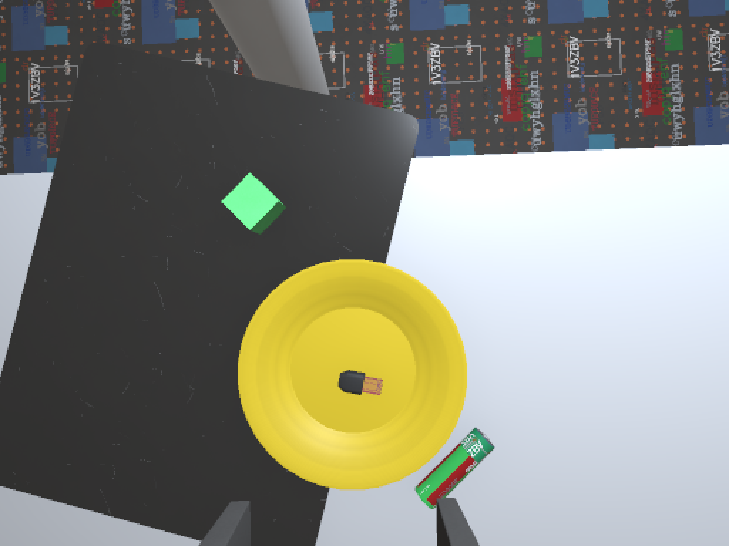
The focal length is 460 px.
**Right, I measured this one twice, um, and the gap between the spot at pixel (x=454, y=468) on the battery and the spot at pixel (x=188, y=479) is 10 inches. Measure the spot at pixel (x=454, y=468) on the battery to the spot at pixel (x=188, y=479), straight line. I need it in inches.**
10 inches

